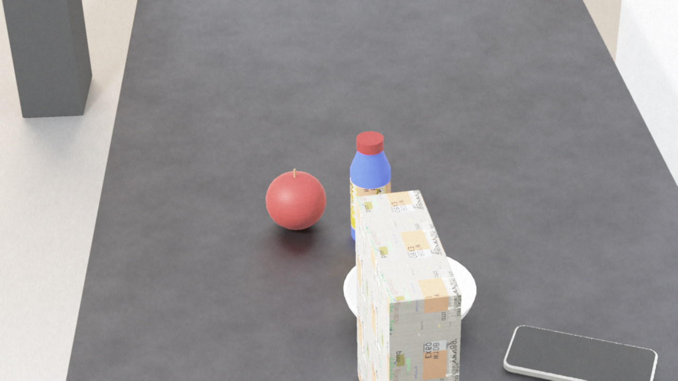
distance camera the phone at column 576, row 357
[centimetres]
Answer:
Measured from the camera, the phone at column 576, row 357 is 130 centimeters away.
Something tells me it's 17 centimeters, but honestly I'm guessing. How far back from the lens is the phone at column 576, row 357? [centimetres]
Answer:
The phone at column 576, row 357 sits 130 centimeters from the camera.
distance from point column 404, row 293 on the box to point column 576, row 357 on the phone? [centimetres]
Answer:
The direct distance between point column 404, row 293 on the box and point column 576, row 357 on the phone works out to 31 centimeters.
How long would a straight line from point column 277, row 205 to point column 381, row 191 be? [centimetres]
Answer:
The segment joining point column 277, row 205 and point column 381, row 191 has a length of 12 centimeters.
